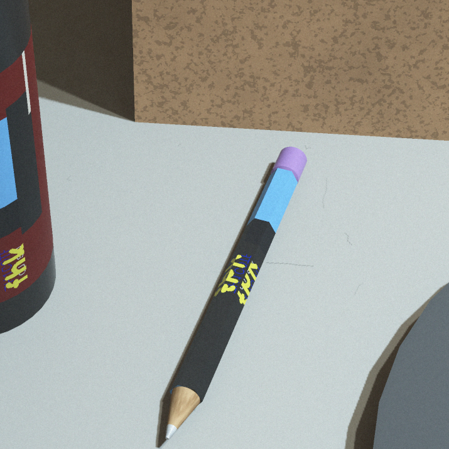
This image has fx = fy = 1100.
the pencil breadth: 0.01 m
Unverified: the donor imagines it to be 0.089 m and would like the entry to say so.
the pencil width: 0.01 m
